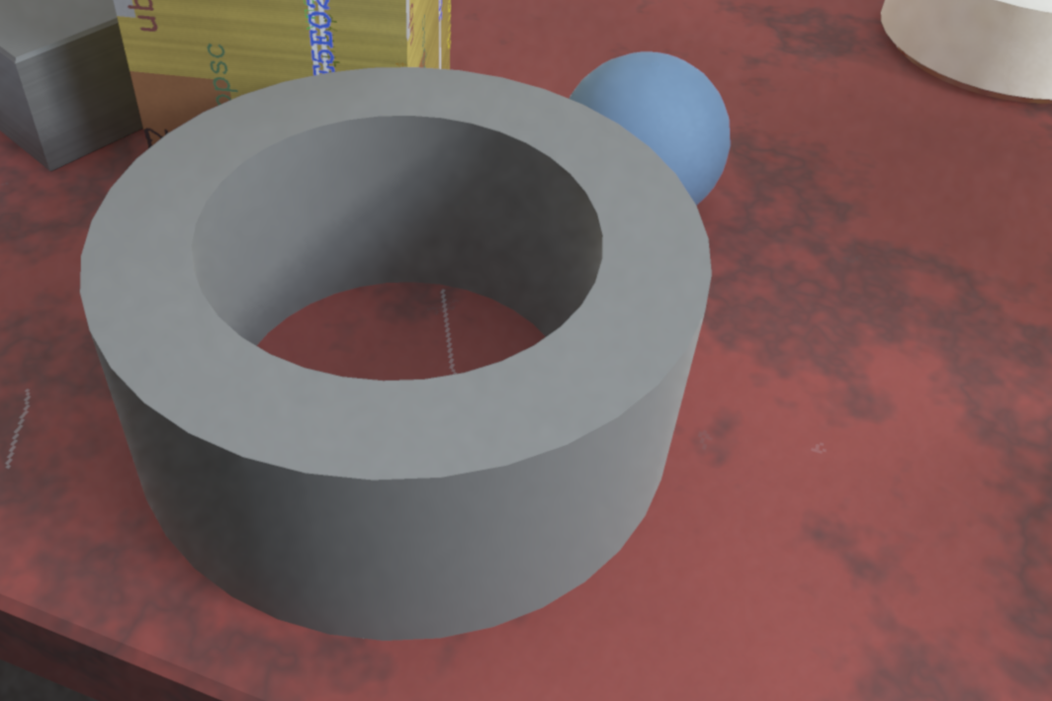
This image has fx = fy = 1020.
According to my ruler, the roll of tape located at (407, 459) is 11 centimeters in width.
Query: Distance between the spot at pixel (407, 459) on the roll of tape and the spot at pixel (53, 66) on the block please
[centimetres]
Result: 17.2
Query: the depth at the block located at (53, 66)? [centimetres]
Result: 26.6
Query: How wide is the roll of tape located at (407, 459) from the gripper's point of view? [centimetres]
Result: 11
